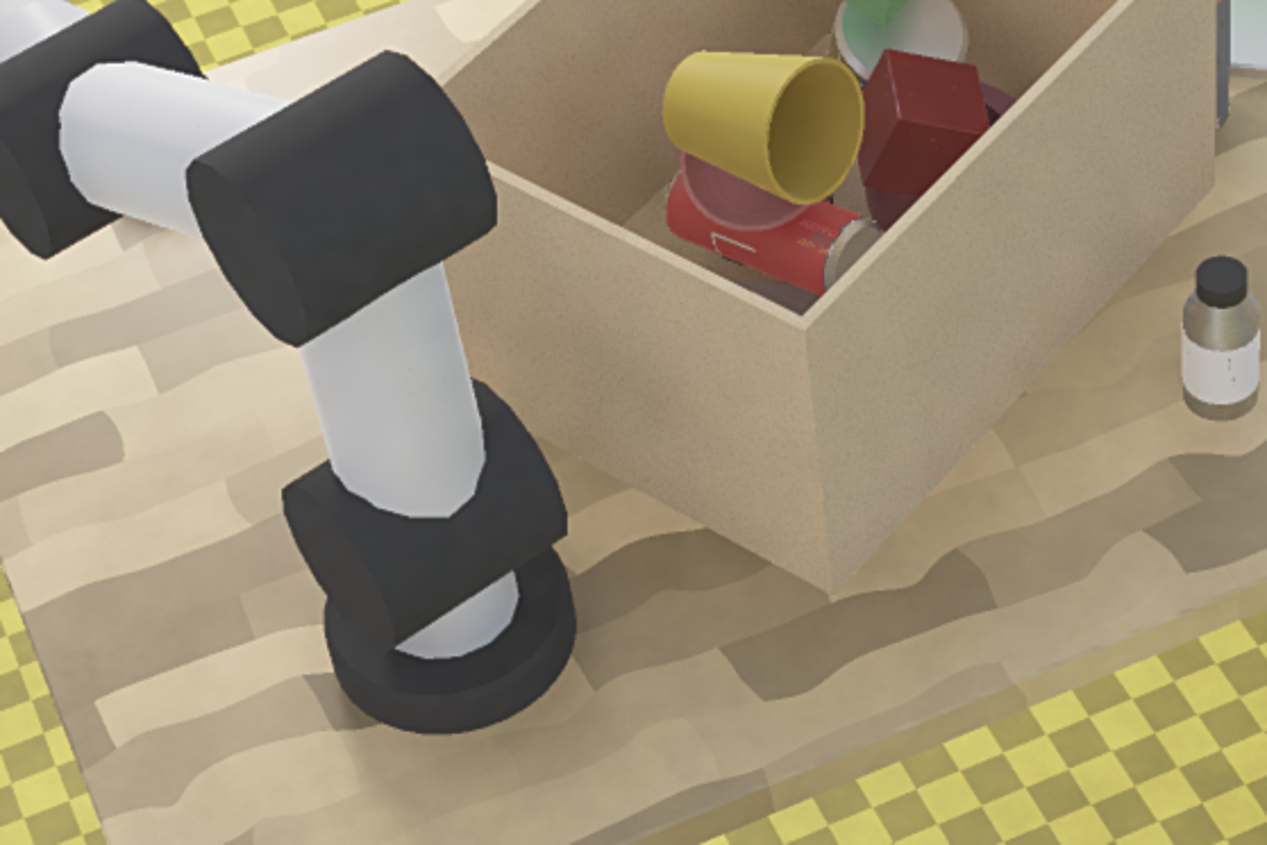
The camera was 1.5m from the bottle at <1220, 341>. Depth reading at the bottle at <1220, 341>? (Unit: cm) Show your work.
Depth ≈ 150.0 cm, as given
So the depth is 150.0 cm.
